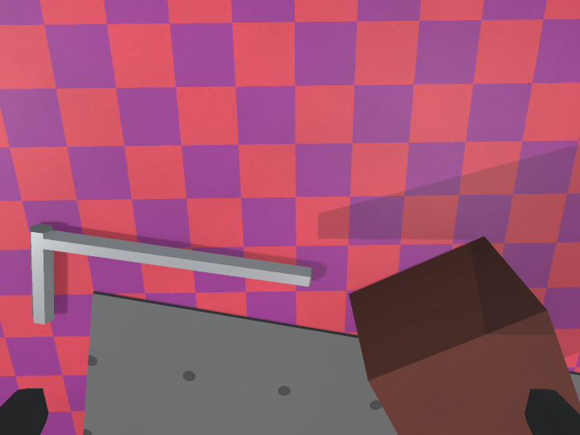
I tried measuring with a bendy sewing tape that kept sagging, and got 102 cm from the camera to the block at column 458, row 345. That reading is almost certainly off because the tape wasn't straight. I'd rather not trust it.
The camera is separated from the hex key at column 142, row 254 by 14 cm.
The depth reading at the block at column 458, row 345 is 12 cm.
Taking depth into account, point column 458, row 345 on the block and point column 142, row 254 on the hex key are 9 cm apart.
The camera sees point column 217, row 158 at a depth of 14 cm.
